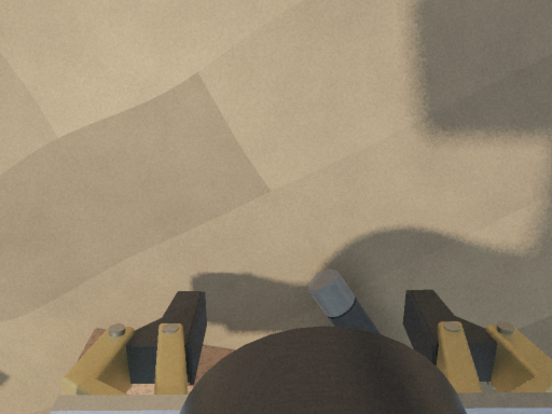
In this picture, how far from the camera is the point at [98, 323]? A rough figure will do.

Approximately 20 cm.

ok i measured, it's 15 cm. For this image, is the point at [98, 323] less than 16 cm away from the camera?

Yes.

